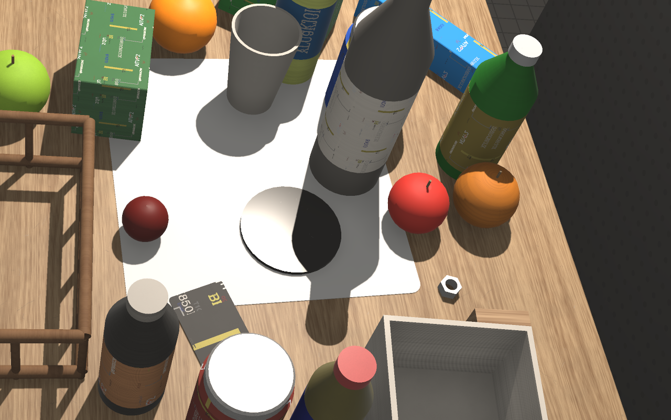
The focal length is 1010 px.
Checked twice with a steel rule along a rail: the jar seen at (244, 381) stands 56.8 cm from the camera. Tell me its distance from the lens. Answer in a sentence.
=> In camera coordinates, the jar seen at (244, 381) has a depth of 56.8 cm.
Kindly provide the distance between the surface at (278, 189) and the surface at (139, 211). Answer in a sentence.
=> The direct distance between the surface at (278, 189) and the surface at (139, 211) works out to 11.8 cm.
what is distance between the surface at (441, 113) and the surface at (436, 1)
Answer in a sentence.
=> Going straight from the surface at (441, 113) to the surface at (436, 1) covers 13.6 cm.
